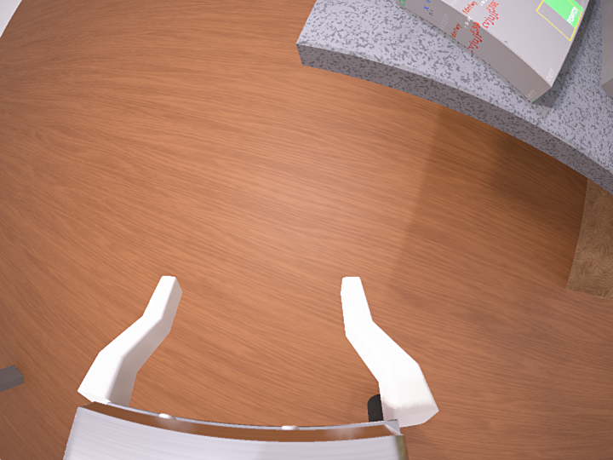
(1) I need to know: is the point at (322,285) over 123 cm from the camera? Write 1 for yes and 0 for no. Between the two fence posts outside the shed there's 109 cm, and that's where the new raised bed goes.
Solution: 0.
